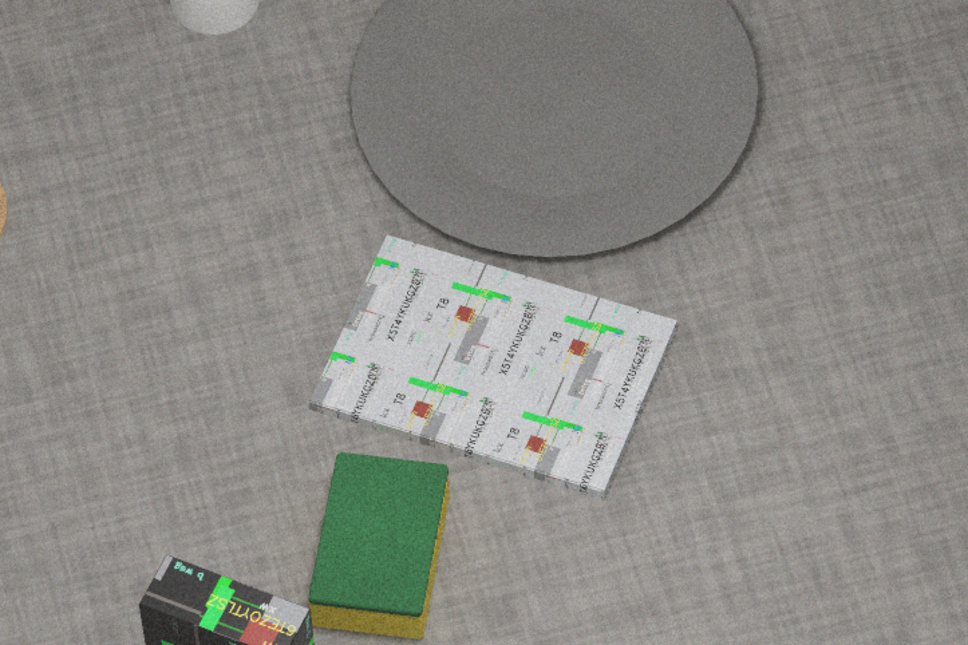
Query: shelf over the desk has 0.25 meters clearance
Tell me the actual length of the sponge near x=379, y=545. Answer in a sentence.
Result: The longest visible dimension of the sponge near x=379, y=545 is 0.11 meters.
